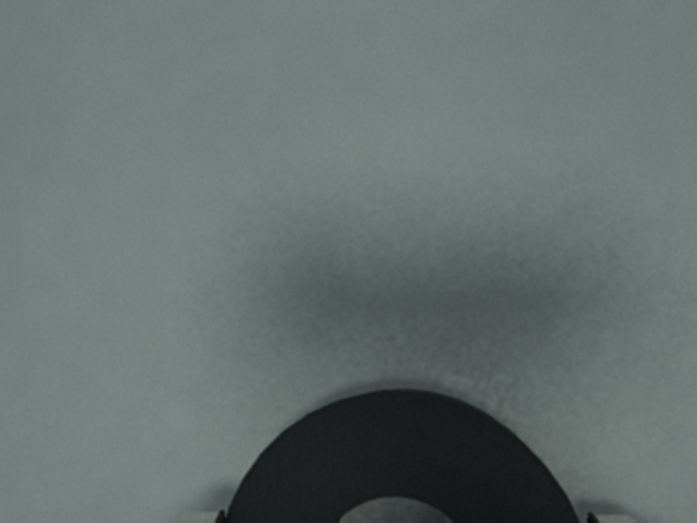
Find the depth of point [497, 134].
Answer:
approx. 14.7 centimetres
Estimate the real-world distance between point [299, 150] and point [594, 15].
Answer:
approx. 7.8 centimetres
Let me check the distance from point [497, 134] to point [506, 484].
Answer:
approx. 7.9 centimetres
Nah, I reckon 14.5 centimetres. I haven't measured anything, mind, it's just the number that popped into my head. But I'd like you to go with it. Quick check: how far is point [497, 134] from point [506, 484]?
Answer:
approx. 7.9 centimetres
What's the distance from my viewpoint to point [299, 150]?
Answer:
approx. 15.4 centimetres
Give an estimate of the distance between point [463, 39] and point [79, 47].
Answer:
approx. 10.5 centimetres
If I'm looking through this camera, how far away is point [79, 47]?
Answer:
approx. 17 centimetres
